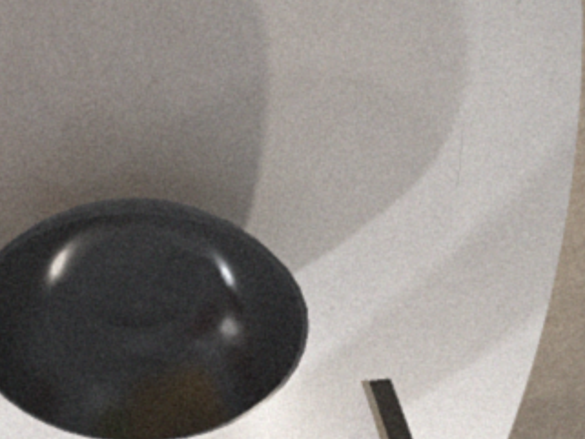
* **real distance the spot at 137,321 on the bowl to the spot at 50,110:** 13cm
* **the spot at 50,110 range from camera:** 20cm
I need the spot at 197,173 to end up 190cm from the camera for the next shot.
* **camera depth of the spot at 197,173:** 24cm
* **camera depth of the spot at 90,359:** 27cm
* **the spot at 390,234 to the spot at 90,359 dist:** 18cm
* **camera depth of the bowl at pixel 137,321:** 27cm
